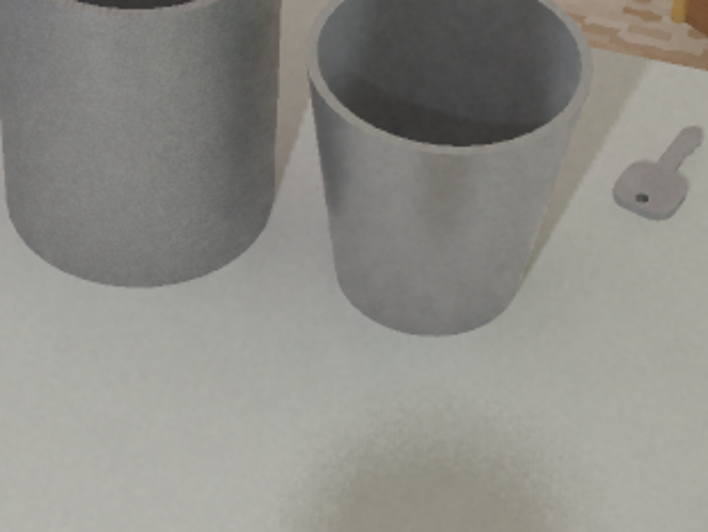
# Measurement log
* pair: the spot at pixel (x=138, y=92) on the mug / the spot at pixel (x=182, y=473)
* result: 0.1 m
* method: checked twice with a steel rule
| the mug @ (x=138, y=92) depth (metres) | 0.617 |
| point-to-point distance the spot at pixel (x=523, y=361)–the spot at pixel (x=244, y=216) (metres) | 0.088 |
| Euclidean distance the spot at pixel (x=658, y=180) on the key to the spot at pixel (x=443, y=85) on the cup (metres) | 0.079 |
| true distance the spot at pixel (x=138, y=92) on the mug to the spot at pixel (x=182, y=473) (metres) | 0.1 |
